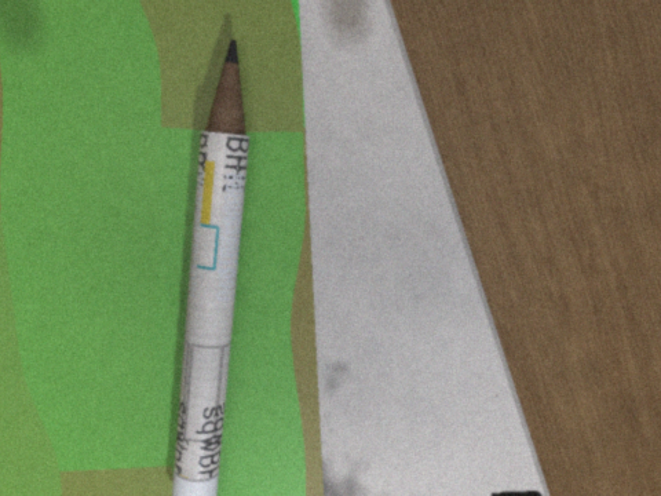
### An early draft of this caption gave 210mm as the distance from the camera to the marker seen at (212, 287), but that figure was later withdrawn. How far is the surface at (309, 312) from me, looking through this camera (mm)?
The distance from the camera to the surface at (309, 312) is 189mm.

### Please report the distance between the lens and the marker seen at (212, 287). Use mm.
The camera sees the marker seen at (212, 287) at a depth of 172mm.

